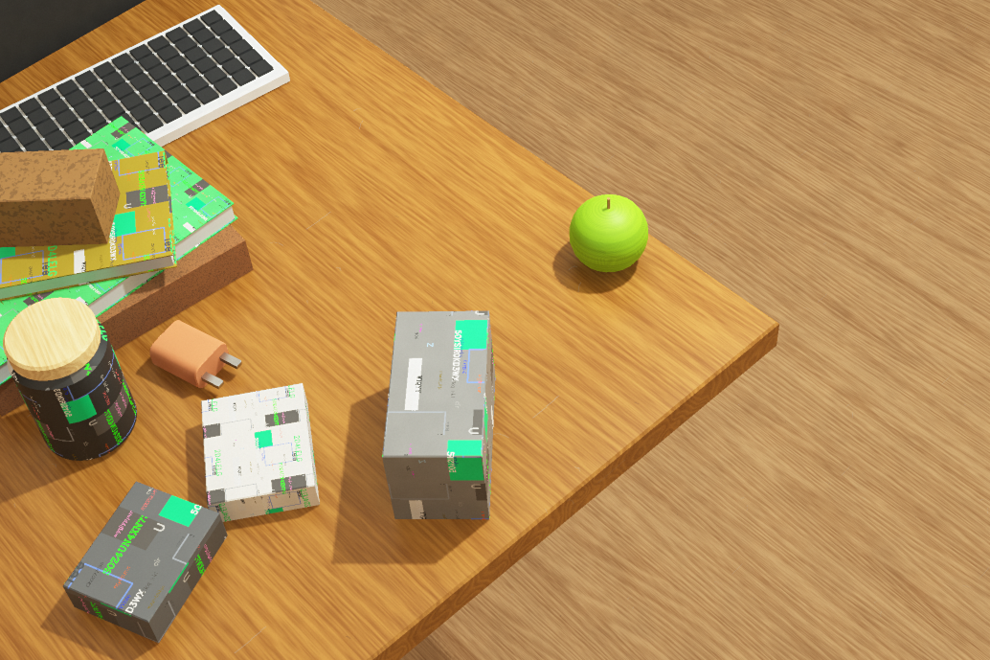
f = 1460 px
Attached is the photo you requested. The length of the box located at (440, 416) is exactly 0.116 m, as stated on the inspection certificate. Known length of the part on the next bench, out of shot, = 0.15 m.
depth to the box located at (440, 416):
0.781 m.
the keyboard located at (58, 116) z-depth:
1.047 m.
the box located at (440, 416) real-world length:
0.116 m.
